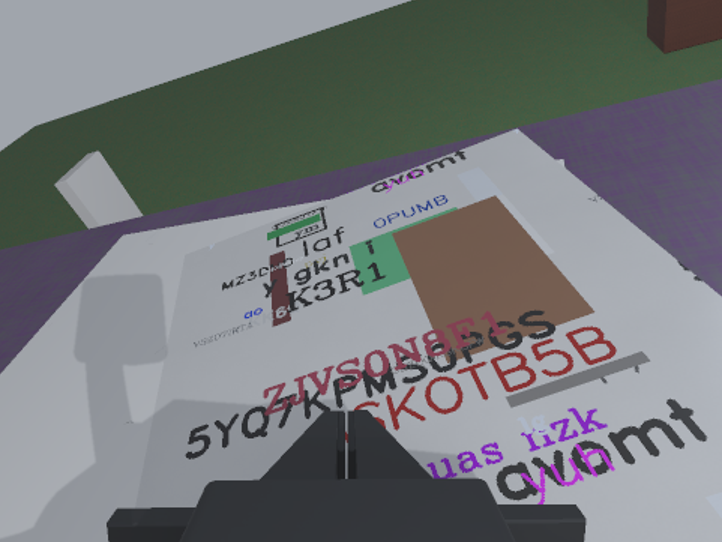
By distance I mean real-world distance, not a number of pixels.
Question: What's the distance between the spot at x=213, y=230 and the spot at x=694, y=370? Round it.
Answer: roughly 26 cm

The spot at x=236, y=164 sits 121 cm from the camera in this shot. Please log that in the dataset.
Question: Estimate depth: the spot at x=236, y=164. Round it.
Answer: 121 cm

